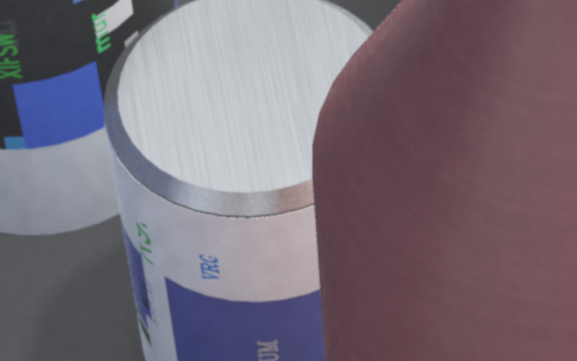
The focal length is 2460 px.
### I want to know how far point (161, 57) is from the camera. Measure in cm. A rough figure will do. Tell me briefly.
Roughly 62 cm.

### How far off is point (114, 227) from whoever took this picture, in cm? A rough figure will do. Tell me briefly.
It's about 72 cm away.

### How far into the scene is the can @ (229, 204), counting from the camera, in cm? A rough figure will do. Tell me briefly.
Depth: 59 cm.

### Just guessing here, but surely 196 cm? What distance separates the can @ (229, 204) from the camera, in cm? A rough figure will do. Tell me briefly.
Somewhere near 59 cm.

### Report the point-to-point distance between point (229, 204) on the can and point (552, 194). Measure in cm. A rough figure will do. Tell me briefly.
roughly 20 cm

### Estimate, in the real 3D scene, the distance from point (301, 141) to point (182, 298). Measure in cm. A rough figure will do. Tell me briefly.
It comes to 6 cm.

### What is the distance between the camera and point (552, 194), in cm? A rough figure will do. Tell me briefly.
Around 40 cm.

